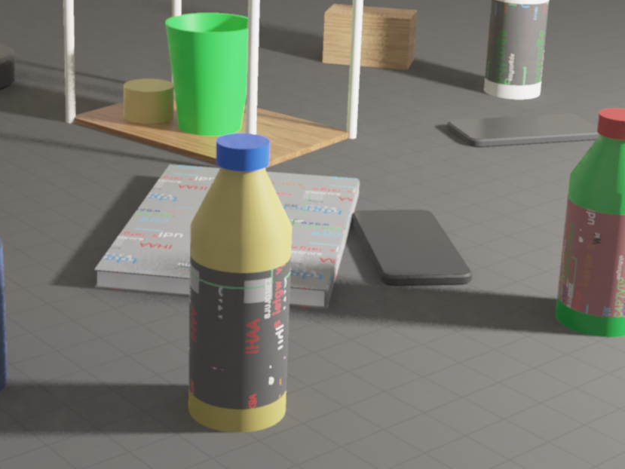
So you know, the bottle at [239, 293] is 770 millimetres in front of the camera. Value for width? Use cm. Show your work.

Distance from the camera = 77.0 cm (as stated)
Endpoints: (190, 282), (289, 283)
Size in pixels = √((289 − 190)² + (283 − 282)²) = 99 px
Focal length ≈ 1360 px
Physical size = distance from the camera × size in pixels ÷ focal length = 77.0 × 99 ÷ 1360 = 5.6 cm
